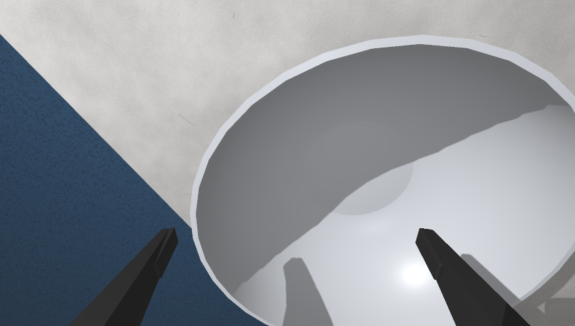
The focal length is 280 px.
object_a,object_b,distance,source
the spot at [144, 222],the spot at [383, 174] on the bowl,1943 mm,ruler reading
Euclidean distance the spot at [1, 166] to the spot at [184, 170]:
2138 mm
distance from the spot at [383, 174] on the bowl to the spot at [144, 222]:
1943 mm
